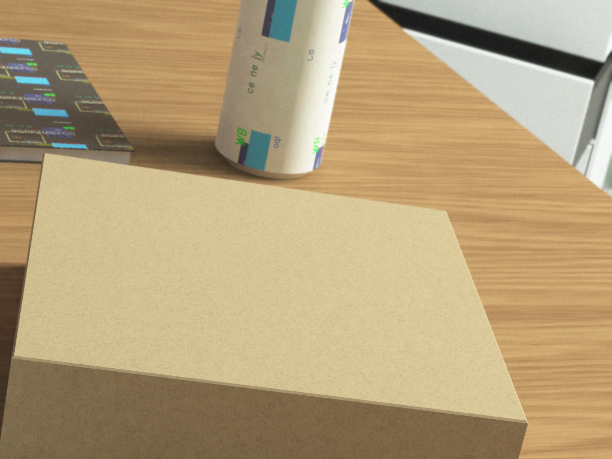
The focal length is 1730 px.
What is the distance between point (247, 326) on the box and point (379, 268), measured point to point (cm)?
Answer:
My estimate is 9.9 cm.
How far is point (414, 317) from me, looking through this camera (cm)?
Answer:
Roughly 73.8 cm.
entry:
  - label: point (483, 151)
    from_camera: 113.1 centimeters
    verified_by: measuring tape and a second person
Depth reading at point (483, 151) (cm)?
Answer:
113.1 cm.
